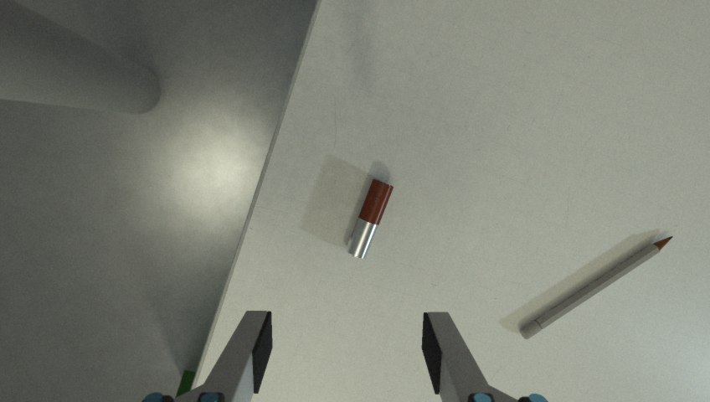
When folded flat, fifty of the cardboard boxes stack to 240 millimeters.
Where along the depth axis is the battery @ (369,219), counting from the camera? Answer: 270 millimeters
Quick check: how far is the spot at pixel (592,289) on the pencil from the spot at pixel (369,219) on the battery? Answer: 184 millimeters
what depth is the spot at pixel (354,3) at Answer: 261 millimeters
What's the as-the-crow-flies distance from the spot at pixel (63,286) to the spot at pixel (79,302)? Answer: 44 millimeters
